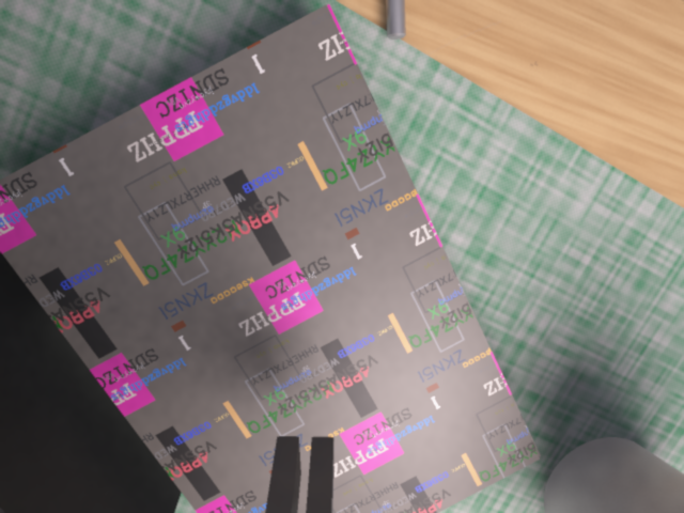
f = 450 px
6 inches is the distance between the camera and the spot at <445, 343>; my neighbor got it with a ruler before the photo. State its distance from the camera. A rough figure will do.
6 inches
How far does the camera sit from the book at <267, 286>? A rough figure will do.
6 inches
